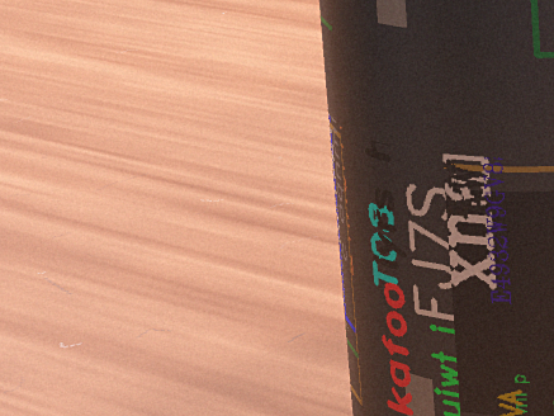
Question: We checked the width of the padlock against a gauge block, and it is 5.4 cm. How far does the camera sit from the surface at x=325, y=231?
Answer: 49 cm

